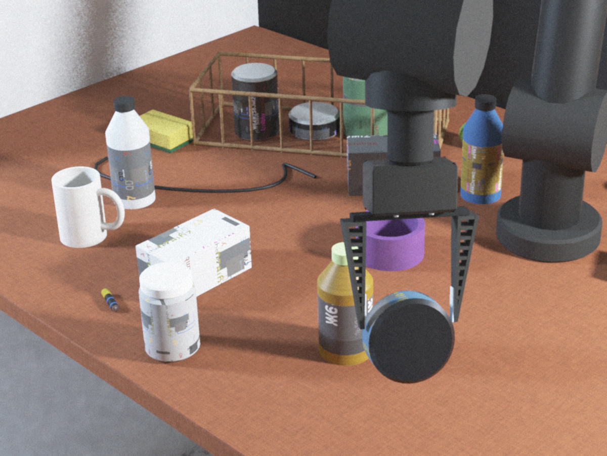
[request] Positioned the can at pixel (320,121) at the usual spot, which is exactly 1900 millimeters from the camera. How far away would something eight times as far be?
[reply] 15200 millimeters
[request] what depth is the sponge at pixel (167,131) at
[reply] 1886 millimeters
